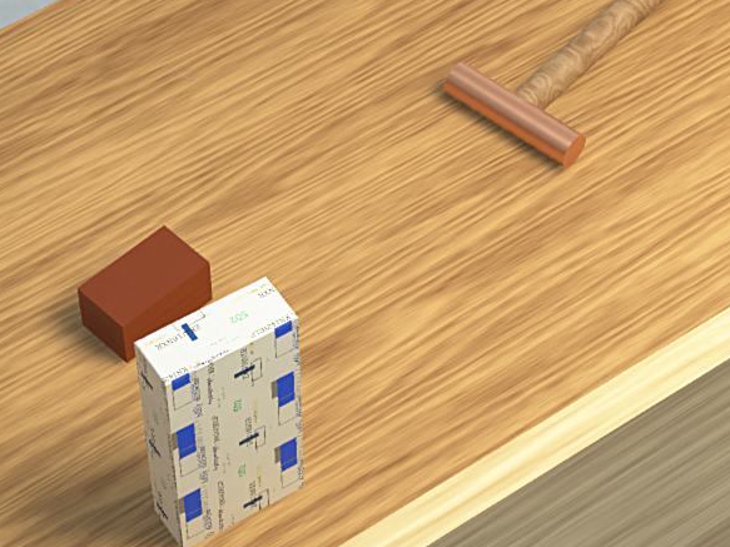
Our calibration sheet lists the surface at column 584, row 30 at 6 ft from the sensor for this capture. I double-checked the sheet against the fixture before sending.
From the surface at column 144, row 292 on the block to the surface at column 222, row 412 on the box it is 0.6 ft.
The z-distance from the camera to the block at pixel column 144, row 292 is 5.4 ft.
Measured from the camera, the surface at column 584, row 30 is 6 ft away.
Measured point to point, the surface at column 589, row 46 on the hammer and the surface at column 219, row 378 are 1.6 ft apart.
